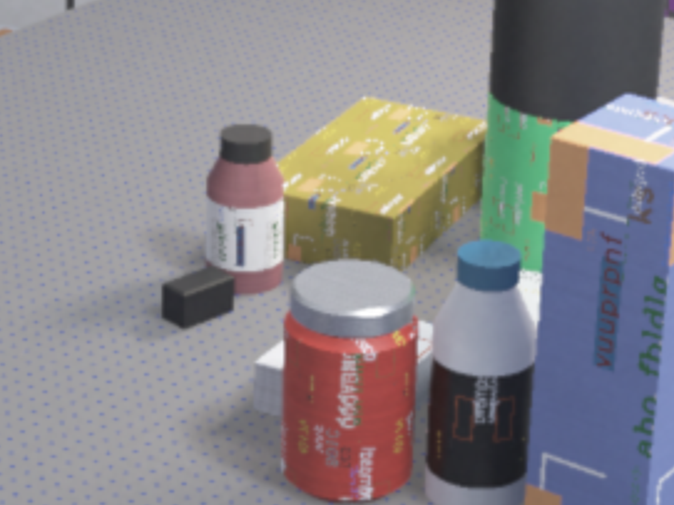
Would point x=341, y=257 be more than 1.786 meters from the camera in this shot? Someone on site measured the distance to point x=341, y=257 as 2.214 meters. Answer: Yes.
